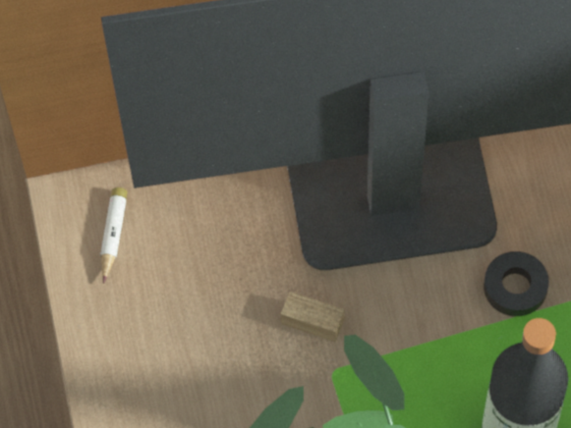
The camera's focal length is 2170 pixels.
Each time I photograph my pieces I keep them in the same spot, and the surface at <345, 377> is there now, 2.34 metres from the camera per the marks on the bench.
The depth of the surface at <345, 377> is 2.34 metres.
